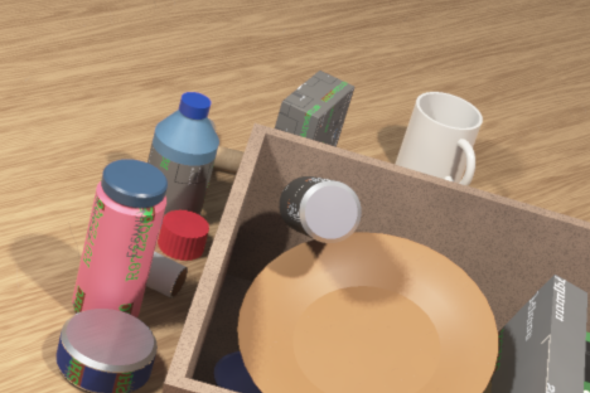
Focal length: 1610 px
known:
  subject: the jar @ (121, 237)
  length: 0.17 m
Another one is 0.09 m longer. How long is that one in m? 0.26
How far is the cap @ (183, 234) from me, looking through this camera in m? 1.95
